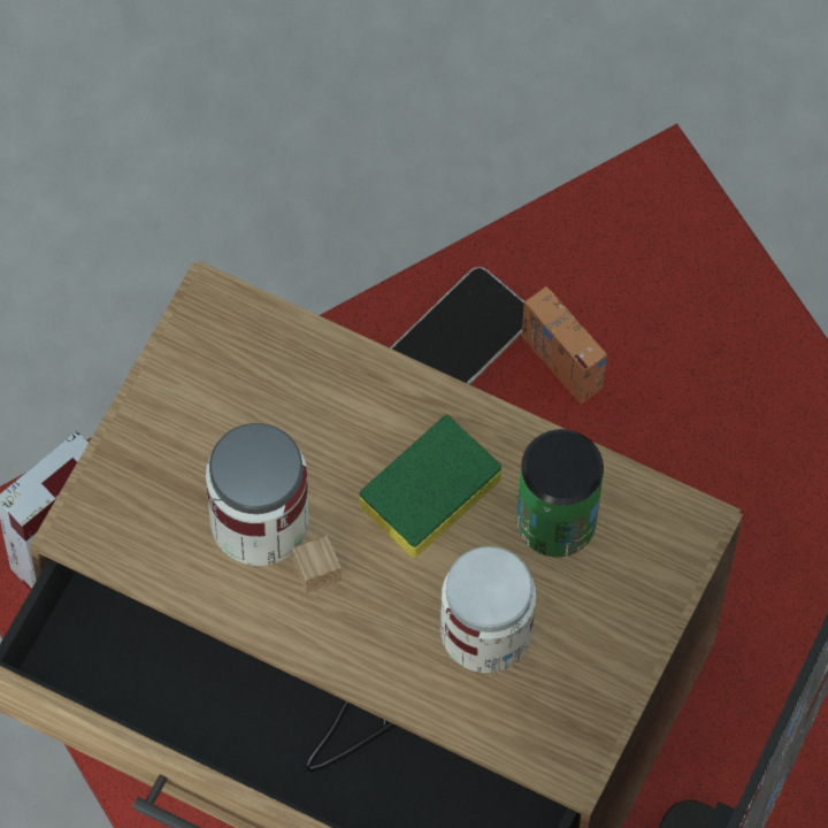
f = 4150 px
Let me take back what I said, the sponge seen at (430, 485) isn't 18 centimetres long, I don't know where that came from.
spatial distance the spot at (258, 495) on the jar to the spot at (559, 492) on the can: 24 centimetres
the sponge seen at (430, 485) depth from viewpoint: 341 centimetres
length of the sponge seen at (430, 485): 11 centimetres
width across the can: 7 centimetres
